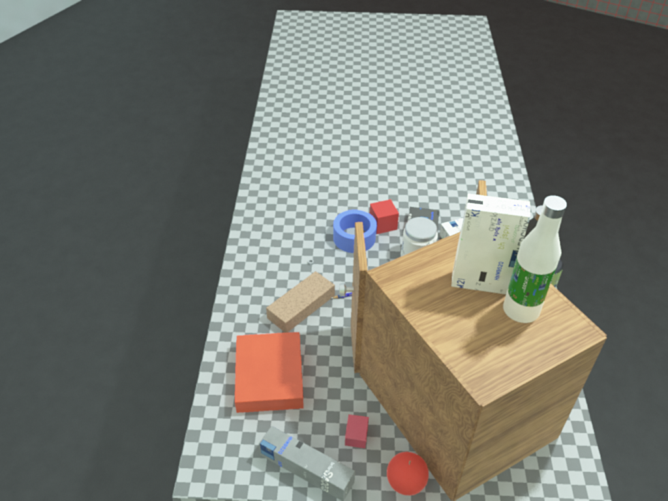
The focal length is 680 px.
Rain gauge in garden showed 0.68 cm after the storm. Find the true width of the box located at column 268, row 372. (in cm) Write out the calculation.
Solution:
Distance from the camera ≈ 134.8 cm
Endpoints: (236, 374), (301, 370)
Size in the image = √((301 - 236)² + (374 - 370)²) = 65 px
Actual size = distance from the camera · size in the image / focal length = 134.8 · 65 / 680 = 12.9 cm
